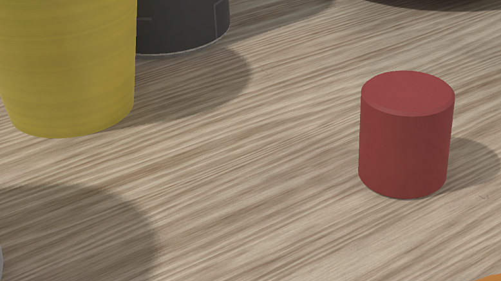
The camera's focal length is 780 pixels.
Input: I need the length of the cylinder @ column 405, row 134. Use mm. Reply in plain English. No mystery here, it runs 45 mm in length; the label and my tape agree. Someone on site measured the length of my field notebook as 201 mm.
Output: The longest visible dimension of the cylinder @ column 405, row 134 is 45 millimeters.
